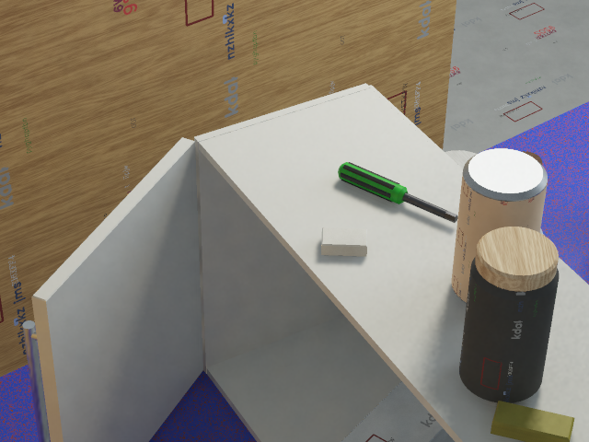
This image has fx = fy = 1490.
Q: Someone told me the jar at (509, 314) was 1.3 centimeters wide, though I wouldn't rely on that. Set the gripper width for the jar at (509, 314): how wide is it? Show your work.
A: Distance ~ 108.6 cm
Edge pixels: (465, 308), (551, 320)
Span in pixels = sqrt((551 - 465)**2 + (320 - 308)**2) = 87 px
Actual span = distance * span in pixels / focal length = 108.6 * 87 / 1490 = 6.3 cm
